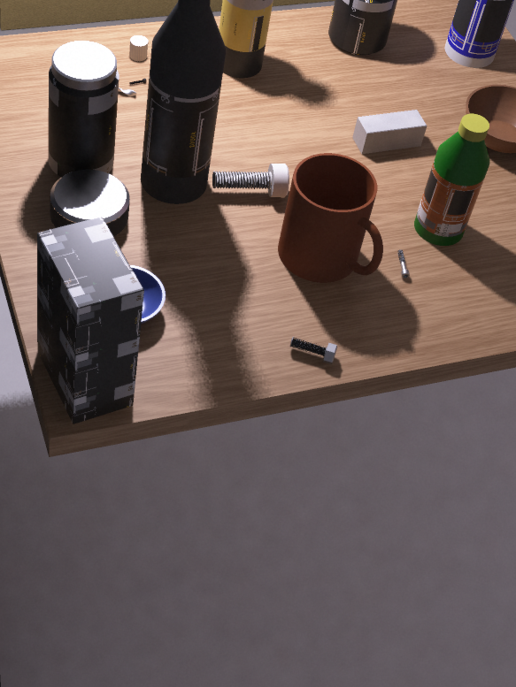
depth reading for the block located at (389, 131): 146 cm
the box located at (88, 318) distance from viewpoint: 105.8 cm
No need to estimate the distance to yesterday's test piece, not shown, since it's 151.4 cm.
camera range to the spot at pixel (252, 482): 205 cm
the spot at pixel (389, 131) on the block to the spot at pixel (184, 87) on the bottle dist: 30.9 cm
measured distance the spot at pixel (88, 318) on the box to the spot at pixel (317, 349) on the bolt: 28.5 cm
